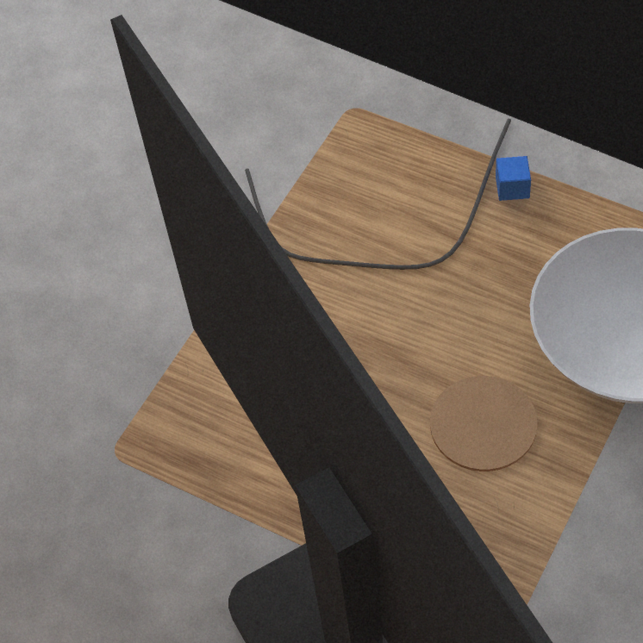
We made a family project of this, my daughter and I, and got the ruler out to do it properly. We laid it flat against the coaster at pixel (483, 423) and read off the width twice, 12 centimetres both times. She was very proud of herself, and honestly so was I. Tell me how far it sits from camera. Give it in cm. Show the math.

Physical size = 12.0 cm (from the question)
Edges: (430, 423), (536, 423)
Size in the image = 536 - 430 = 106 px
Focal length ~ 1450 px
Depth = focal length * physical size / size in the image = 1450 * 12.0 / 106 = 164.2 cm
